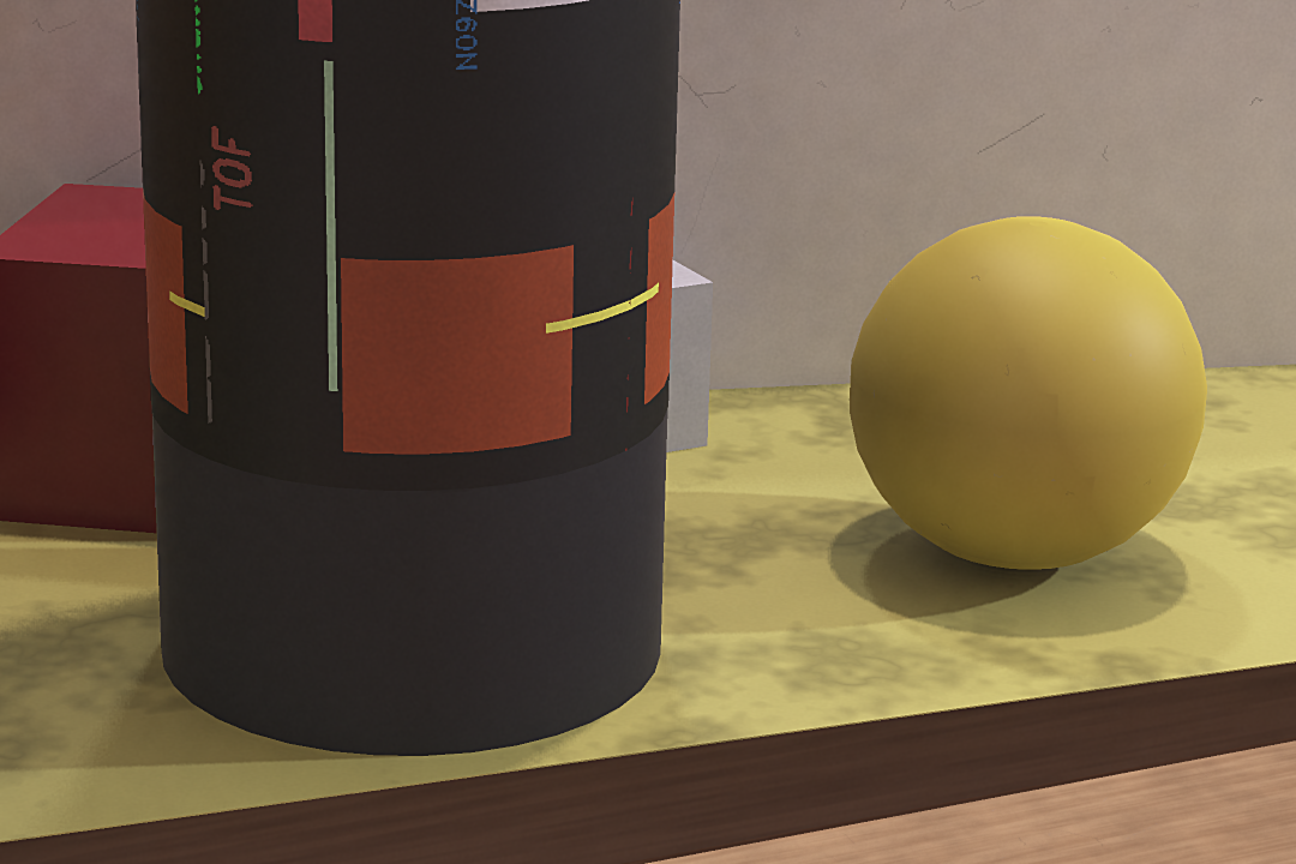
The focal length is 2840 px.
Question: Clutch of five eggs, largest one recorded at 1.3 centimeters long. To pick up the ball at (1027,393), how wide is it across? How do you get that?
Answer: Depth ≈ 44.6 cm
Edge pixels: (869, 472), (1186, 314)
Size in pixels = √((1186 − 869)² + (472 − 314)²) = 354 px
True size = depth × size in pixels ÷ focal length = 44.6 × 354 ÷ 2840 = 5.6 cm
